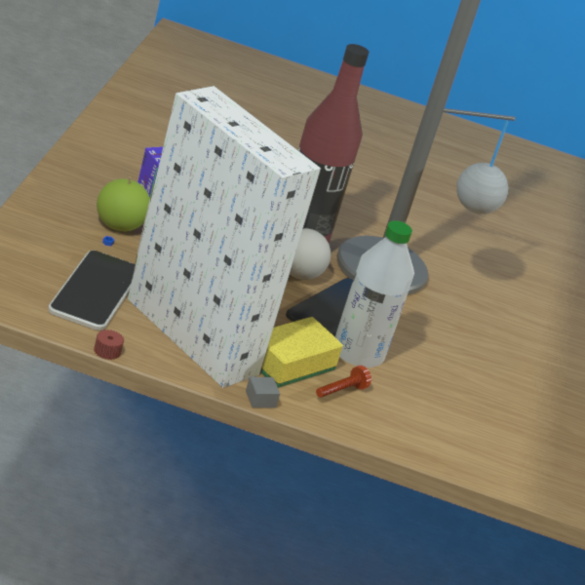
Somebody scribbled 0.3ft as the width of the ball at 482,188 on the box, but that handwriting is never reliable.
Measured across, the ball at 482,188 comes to 0.2ft.
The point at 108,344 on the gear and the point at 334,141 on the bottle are 1.3ft apart.
